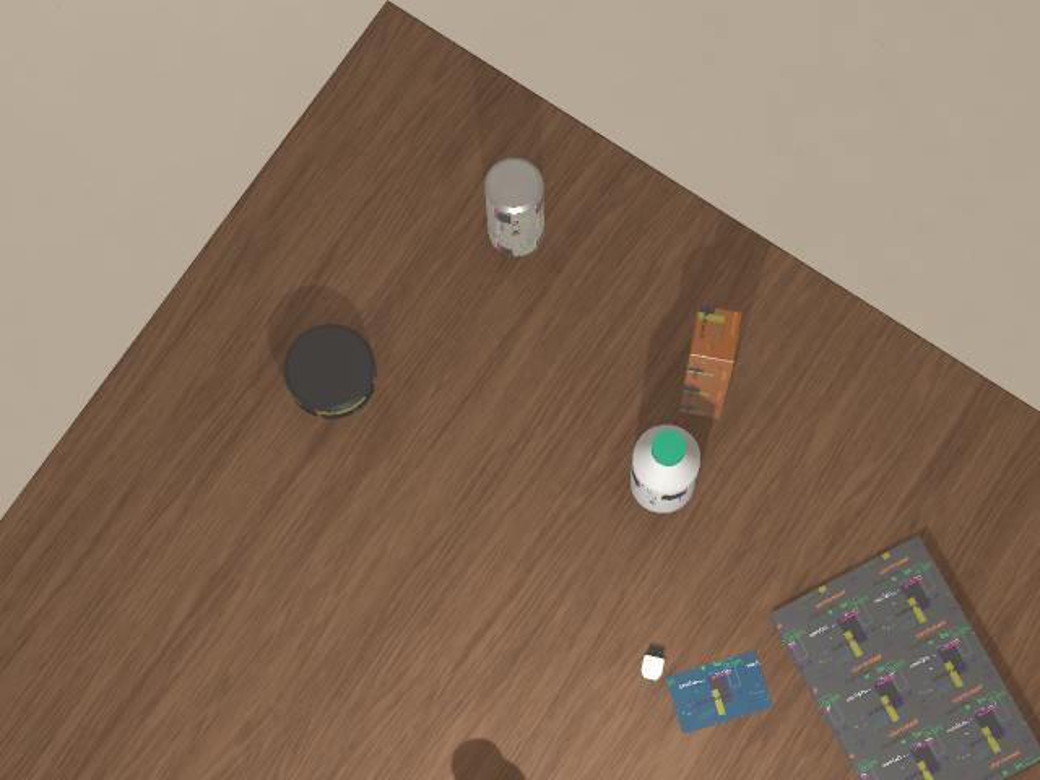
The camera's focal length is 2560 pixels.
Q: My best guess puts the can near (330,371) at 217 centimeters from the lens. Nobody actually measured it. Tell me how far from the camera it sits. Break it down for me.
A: Actual size ≈ 8.4 cm
Opposite edges: (285, 371), (376, 371)
Apparent size = 376 - 285 = 91 px
Depth = focal length * actual size / apparent size = 2560 * 8.4 / 91 = 236.3 cm
